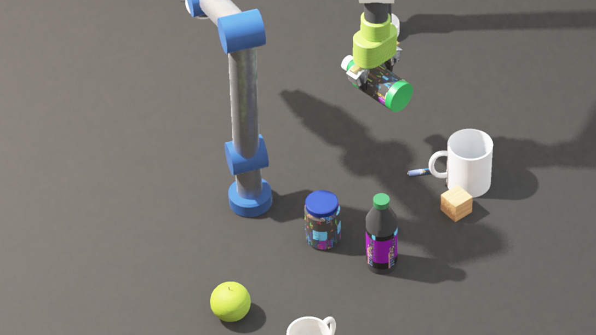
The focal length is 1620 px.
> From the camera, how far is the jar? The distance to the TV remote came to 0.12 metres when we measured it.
3.07 metres
